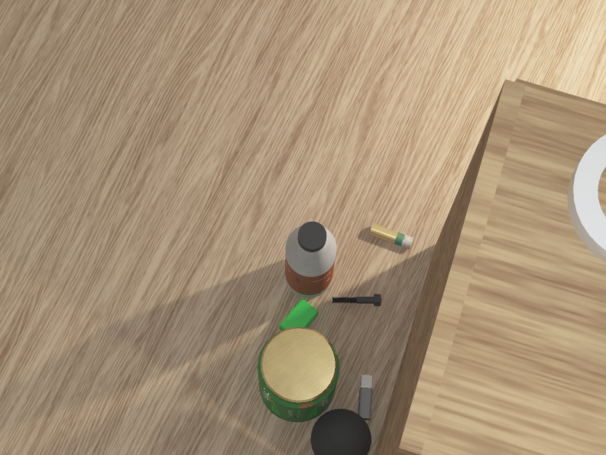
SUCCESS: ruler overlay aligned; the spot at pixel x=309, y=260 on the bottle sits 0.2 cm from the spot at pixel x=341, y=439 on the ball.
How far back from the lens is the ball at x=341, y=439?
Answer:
1.526m
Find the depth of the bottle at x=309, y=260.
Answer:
1.499m
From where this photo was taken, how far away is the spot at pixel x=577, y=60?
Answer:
1.719m
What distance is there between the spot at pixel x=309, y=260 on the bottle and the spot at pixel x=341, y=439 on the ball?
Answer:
Roughly 0.198m. The 0.2 cm figure must have the wrong number or unit.
